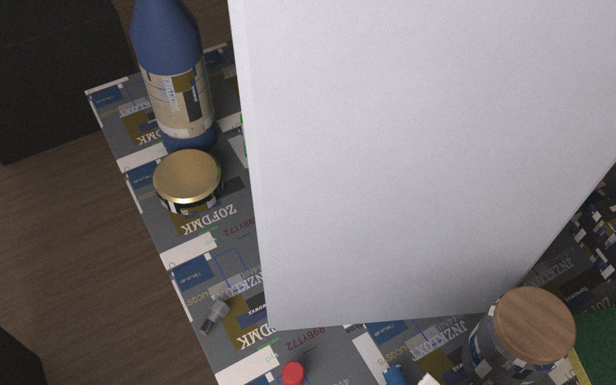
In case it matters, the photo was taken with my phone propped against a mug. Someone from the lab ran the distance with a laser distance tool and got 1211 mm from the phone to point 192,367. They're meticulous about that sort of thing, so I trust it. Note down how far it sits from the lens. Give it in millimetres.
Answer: 1211 mm.
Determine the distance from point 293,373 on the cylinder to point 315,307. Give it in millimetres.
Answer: 63 mm.
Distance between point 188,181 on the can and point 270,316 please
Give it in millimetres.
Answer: 188 mm.
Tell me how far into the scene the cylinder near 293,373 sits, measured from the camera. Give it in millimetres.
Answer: 500 mm.
